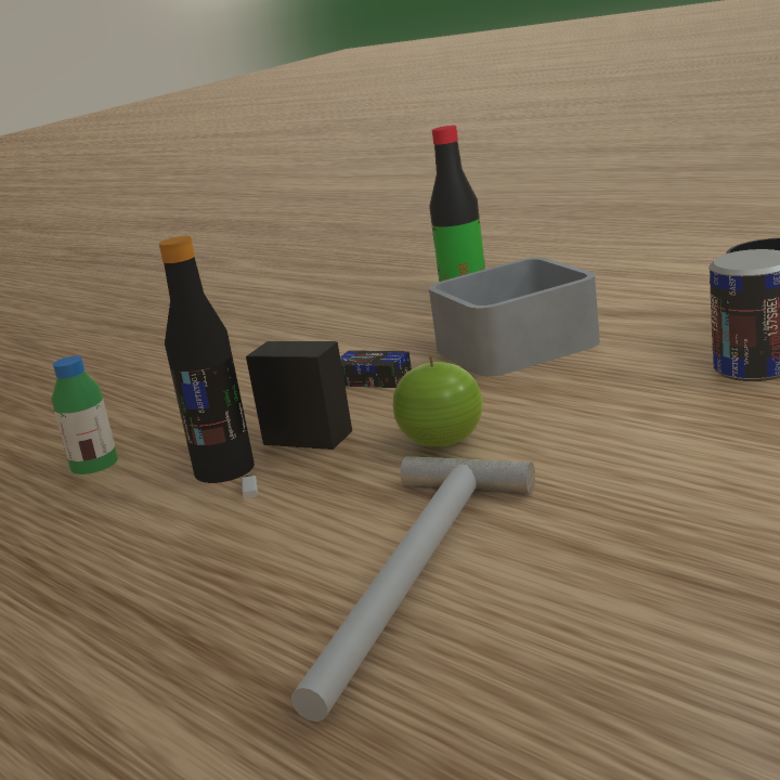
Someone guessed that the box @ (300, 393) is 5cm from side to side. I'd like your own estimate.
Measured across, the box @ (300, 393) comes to 9cm.
